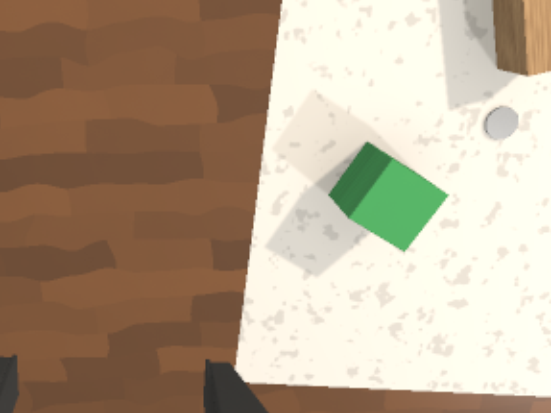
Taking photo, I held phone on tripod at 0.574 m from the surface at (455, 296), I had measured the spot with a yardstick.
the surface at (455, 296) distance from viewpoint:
0.574 m
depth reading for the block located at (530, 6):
0.452 m
